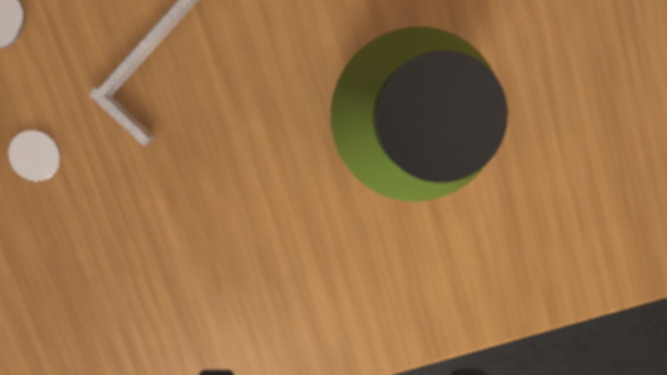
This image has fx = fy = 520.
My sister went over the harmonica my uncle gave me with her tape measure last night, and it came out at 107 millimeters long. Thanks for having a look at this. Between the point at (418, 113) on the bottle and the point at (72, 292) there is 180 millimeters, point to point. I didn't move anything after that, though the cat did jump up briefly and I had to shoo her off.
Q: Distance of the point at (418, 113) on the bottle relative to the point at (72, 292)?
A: Measured in 3D, the distance from the point at (418, 113) on the bottle to the point at (72, 292) is 180 millimeters.
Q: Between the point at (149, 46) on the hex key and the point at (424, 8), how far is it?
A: Between the point at (149, 46) on the hex key and the point at (424, 8), the distance is 105 millimeters.
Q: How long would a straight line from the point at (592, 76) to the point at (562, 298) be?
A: From the point at (592, 76) to the point at (562, 298) it is 91 millimeters.
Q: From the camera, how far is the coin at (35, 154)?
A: Measured from the camera, the coin at (35, 154) is 208 millimeters away.
